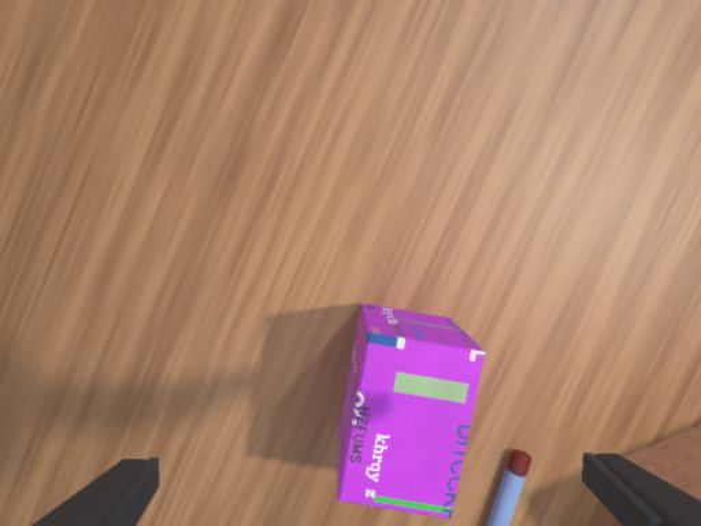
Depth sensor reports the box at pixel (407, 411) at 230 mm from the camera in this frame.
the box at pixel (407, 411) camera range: 230 mm
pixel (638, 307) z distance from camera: 304 mm
